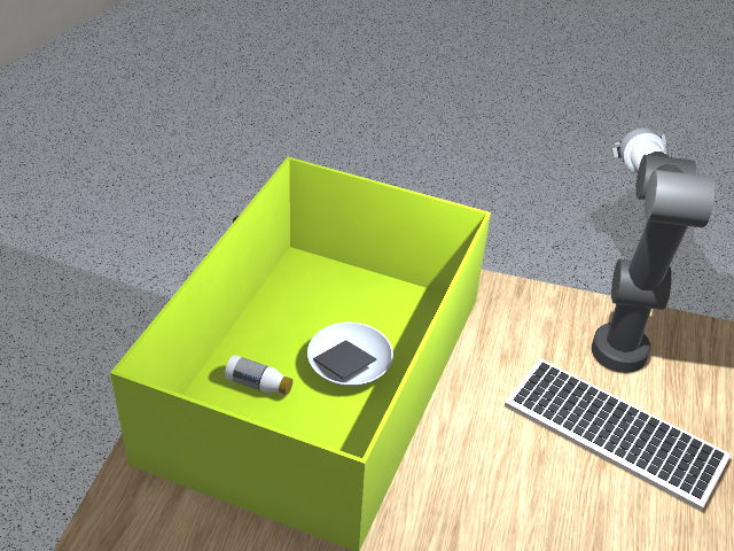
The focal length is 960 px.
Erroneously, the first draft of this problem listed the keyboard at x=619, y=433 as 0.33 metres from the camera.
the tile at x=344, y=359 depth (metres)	1.69
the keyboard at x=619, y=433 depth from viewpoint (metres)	1.62
